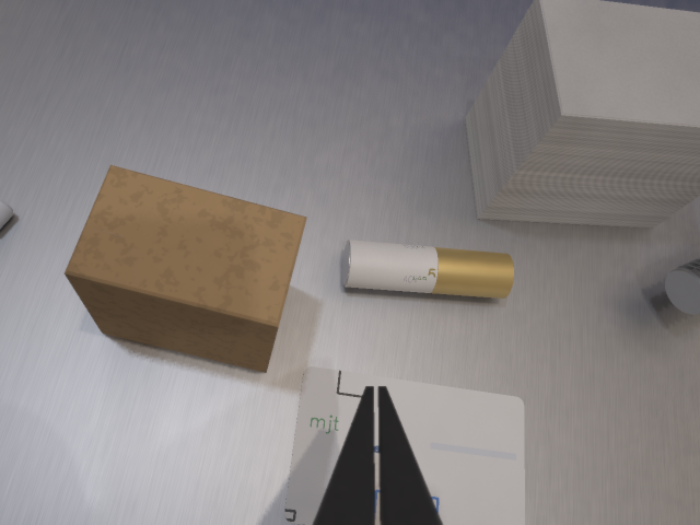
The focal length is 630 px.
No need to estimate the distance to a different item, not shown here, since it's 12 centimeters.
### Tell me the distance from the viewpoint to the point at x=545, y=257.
approx. 27.2 centimeters

